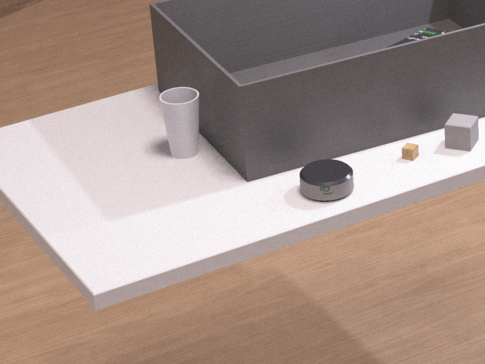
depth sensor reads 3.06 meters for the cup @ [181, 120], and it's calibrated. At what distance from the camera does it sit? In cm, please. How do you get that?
Depth ~ 306.0 cm (your figure)
There's nothing to calculate: the depth is 306.0 cm.
